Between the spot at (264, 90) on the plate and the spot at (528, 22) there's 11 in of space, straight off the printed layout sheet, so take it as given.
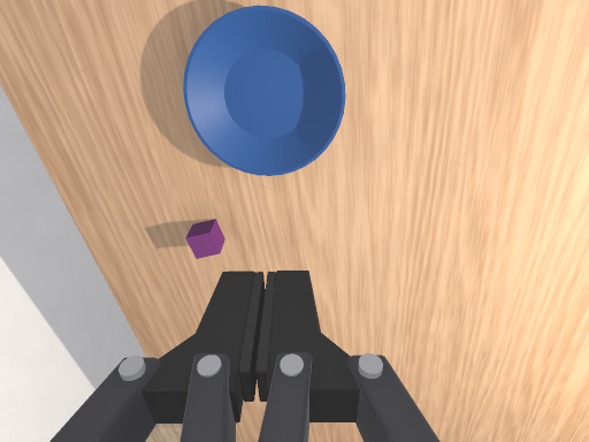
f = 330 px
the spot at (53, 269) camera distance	32.6 in
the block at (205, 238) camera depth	17.3 in
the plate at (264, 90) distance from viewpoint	14.7 in
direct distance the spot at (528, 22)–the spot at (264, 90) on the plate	11 in
